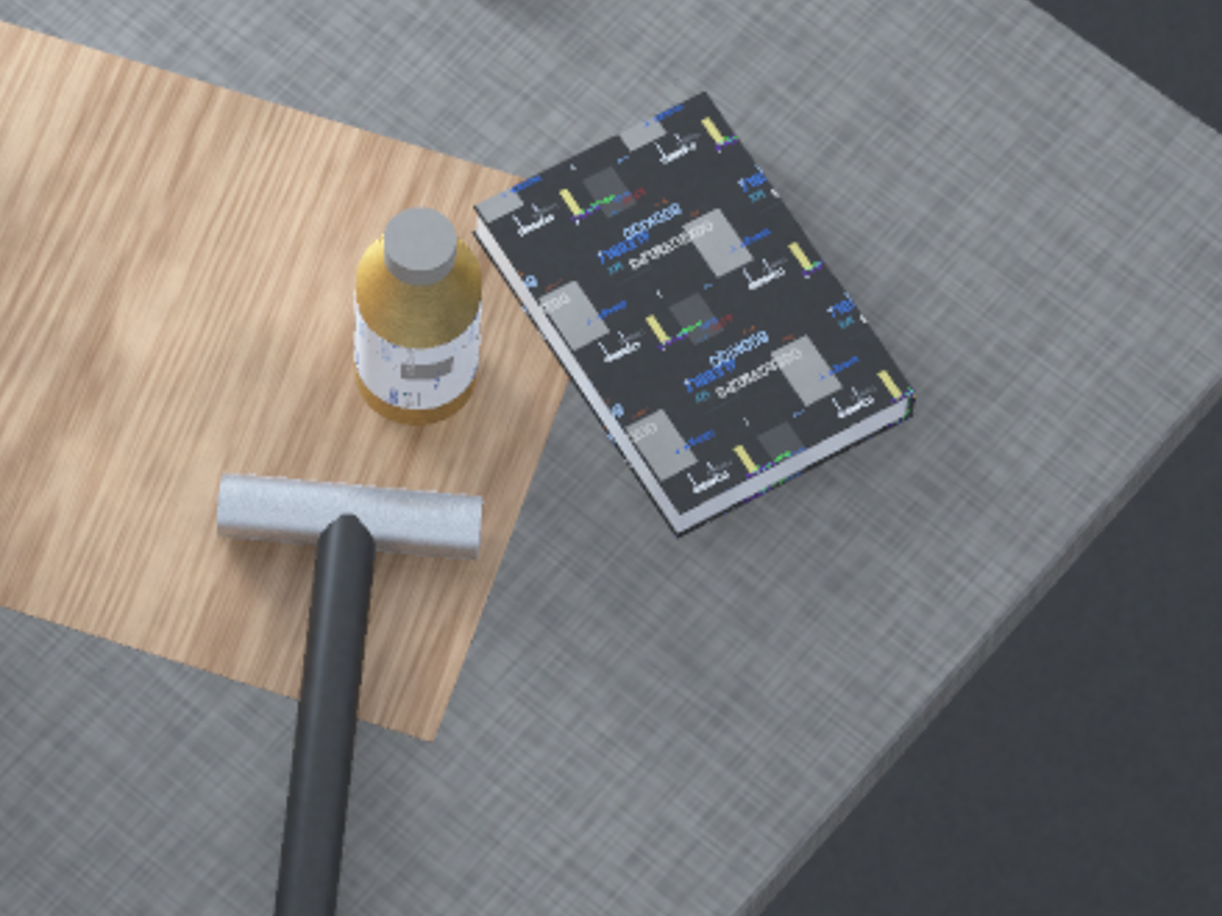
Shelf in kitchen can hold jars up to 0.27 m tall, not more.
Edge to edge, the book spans 0.12 m.
